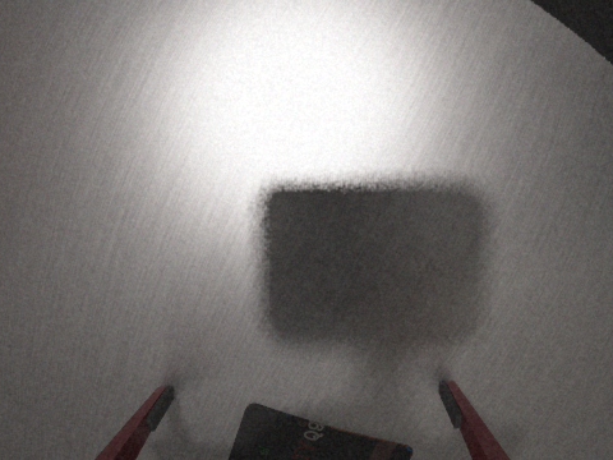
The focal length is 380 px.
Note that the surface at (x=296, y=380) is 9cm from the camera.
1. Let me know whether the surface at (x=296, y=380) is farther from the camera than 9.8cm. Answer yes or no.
no
